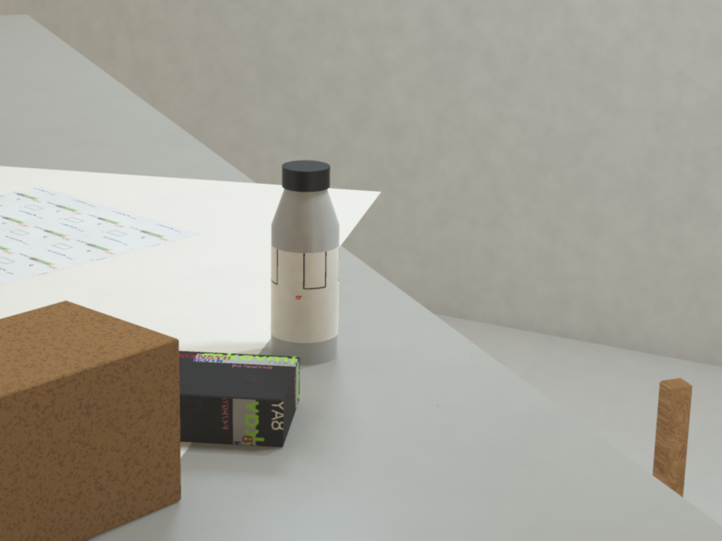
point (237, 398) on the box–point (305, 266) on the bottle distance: 13.8 centimetres.
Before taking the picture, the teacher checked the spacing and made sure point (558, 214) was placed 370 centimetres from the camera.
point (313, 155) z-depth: 396.4 centimetres.
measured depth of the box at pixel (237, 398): 90.1 centimetres.
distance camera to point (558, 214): 370 centimetres.
